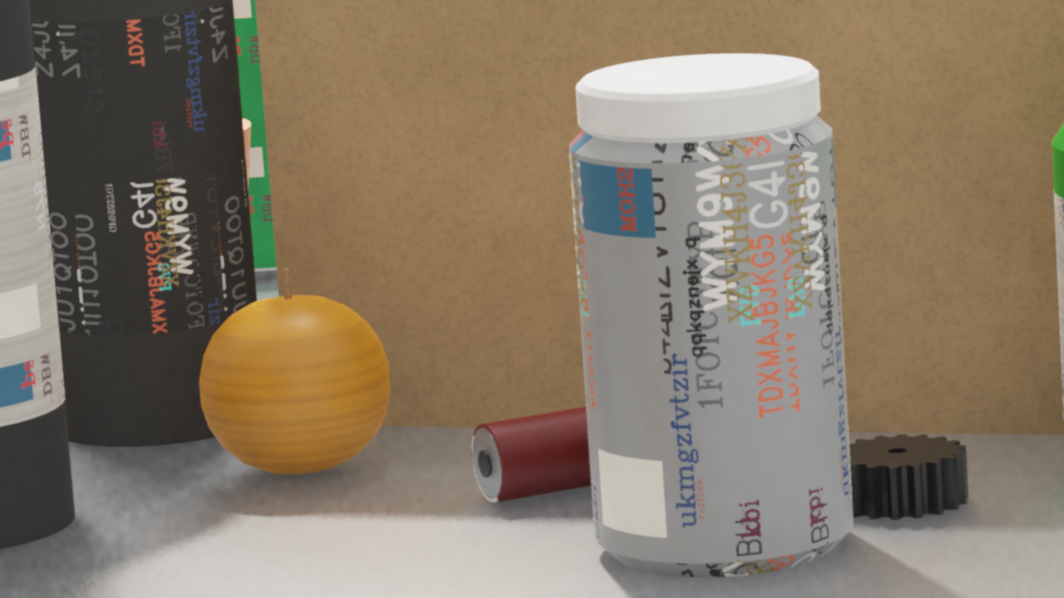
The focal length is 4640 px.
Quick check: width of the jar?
8 cm
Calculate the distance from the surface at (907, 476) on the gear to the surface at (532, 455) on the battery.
13 cm
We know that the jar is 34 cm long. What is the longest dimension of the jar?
34 cm
